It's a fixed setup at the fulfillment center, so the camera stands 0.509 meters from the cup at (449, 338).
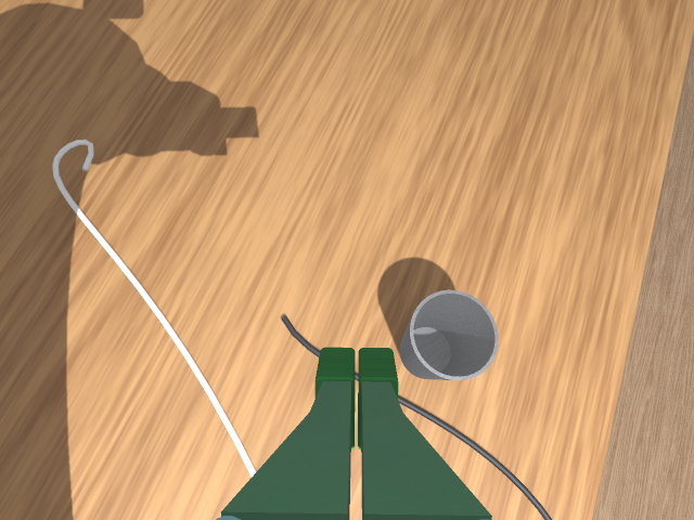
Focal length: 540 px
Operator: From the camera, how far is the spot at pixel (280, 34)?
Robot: 0.608 meters
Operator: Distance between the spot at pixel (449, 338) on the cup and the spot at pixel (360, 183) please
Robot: 0.18 meters
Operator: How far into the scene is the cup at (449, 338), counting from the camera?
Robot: 0.509 meters
